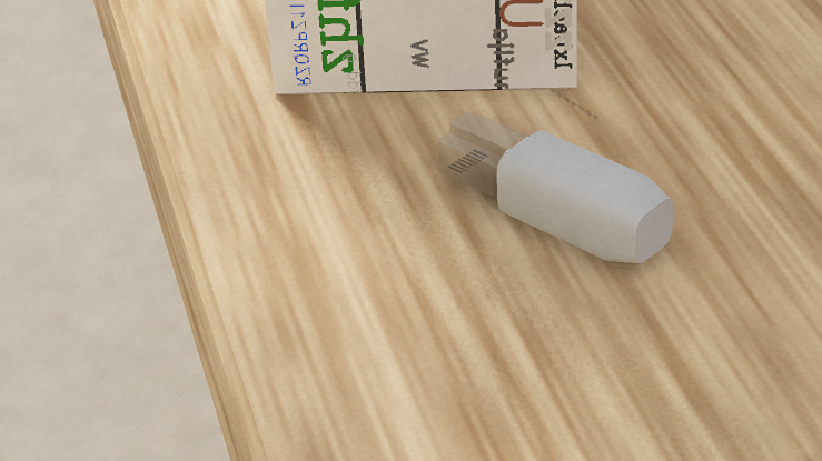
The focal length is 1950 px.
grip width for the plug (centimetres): 1.6
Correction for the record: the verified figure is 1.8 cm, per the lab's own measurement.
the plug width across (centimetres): 1.8
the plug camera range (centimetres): 37.6
